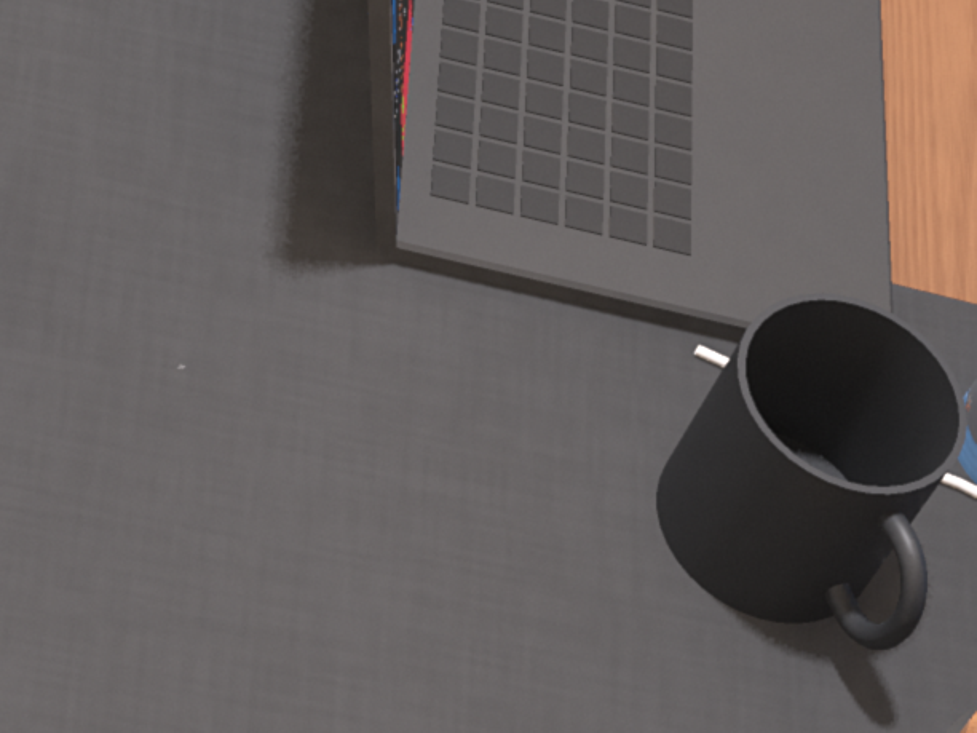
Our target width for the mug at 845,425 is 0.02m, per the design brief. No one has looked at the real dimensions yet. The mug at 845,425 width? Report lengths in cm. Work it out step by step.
Distance ≈ 135.7 cm
Edges: (688, 426), (933, 492)
Apparent span = √((933 - 688)² + (492 - 426)²) = 254 px
Focal length ≈ 3620 px
True span = distance × apparent span / focal length = 135.7 × 254 / 3620 = 9.5 cm
